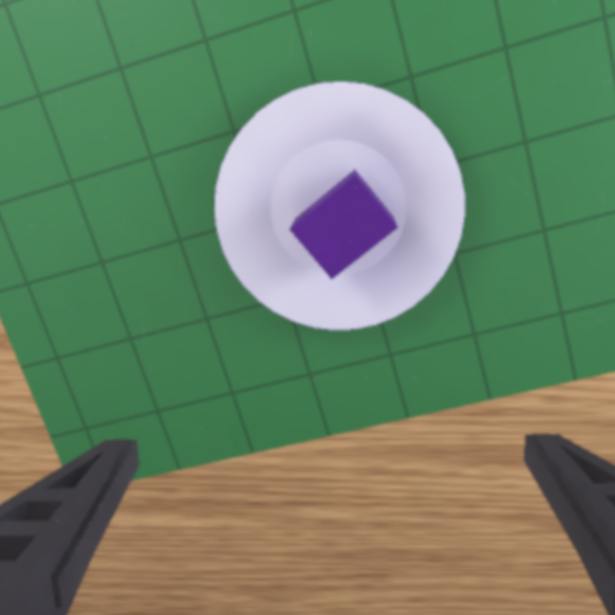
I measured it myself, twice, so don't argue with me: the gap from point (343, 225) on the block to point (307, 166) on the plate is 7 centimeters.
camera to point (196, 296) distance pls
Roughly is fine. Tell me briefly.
53 centimeters from the camera.
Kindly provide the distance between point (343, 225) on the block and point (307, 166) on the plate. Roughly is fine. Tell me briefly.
7 centimeters, going by the figure you gave.
